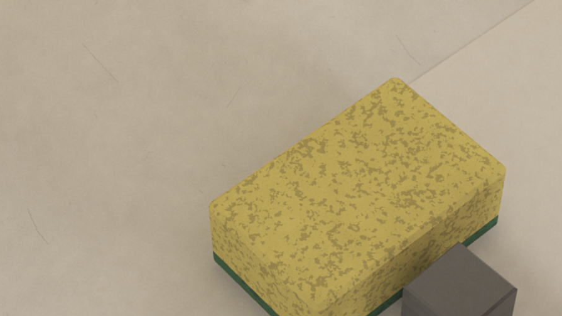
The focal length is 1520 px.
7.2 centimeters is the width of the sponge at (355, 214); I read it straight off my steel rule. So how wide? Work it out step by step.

Real span = 7.2 cm (your figure)
Answer: 7.2 cm
